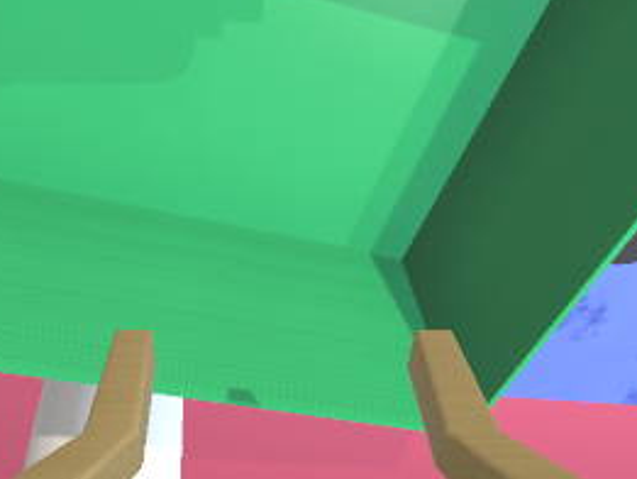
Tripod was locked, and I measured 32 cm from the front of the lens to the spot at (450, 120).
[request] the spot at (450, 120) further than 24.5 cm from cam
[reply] Yes.
